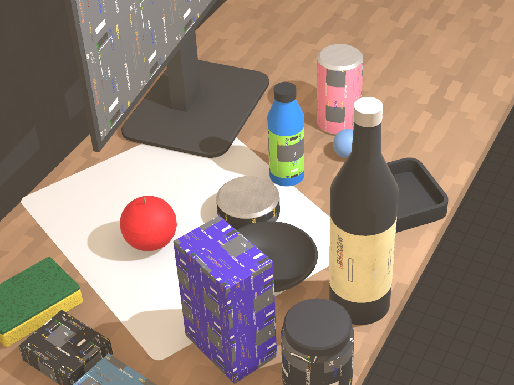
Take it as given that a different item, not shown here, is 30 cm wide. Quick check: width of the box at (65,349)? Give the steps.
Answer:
Distance from the camera ≈ 116.3 cm
Edges: (40, 372), (90, 328)
Span in pixels = √((90 - 40)² + (372 - 328)²) = 67 px
Focal length ≈ 1000 px
Actual span = distance from the camera · span in pixels / focal length = 116.3 · 67 / 1000 = 7.8 cm
